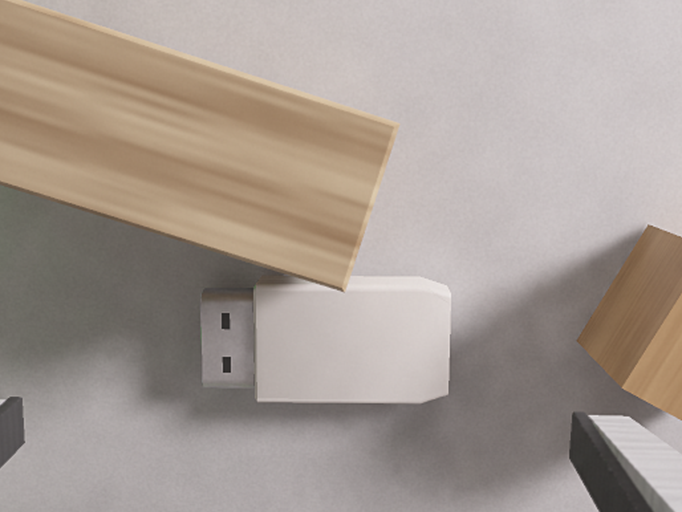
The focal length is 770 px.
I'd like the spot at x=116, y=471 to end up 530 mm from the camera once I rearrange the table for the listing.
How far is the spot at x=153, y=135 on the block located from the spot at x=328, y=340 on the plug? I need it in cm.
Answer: 6
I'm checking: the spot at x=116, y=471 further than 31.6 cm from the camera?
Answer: No.
